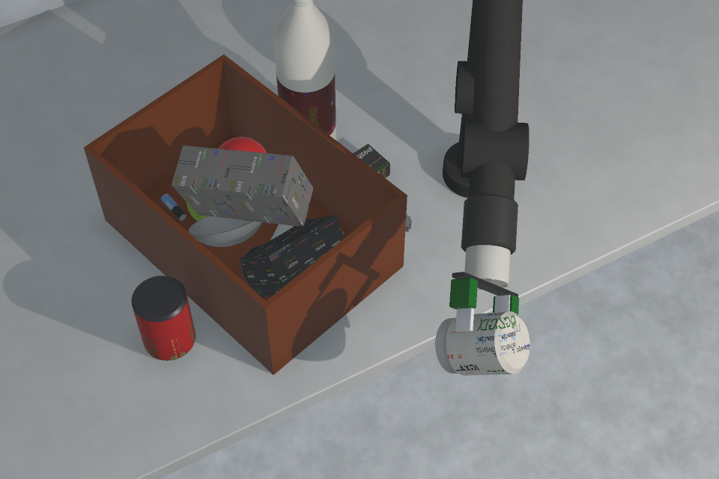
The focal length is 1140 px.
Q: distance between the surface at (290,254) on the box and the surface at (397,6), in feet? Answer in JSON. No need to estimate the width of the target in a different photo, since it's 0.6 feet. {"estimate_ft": 2.2}
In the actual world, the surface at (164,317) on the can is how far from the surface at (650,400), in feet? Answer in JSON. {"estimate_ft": 4.3}
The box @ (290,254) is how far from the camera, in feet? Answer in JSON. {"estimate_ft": 5.1}
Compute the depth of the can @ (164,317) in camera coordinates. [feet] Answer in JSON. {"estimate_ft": 4.9}
